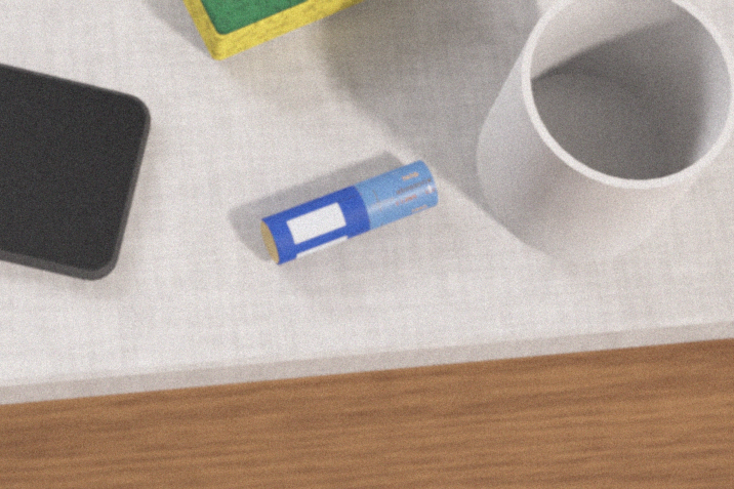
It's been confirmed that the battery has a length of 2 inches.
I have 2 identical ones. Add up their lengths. That comes to 4 inches.
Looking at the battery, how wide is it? 0.5 inches wide.
